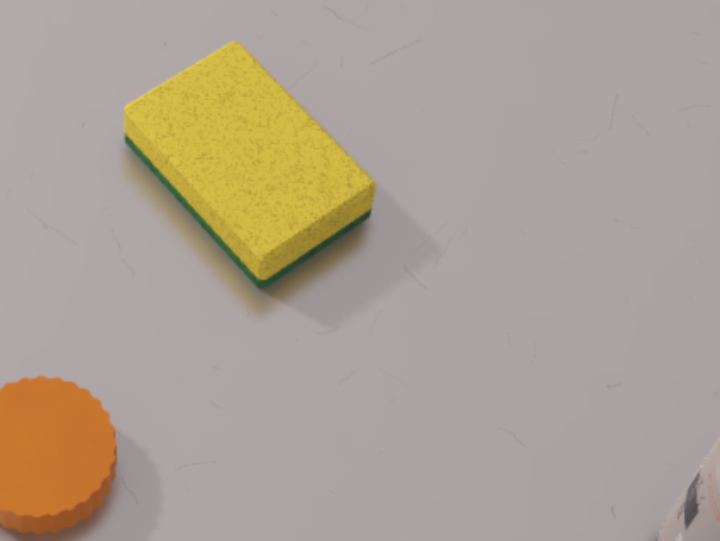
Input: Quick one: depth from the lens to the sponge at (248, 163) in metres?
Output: 0.705 m
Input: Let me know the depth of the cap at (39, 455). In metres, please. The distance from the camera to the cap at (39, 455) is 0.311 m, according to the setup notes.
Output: 0.311 m
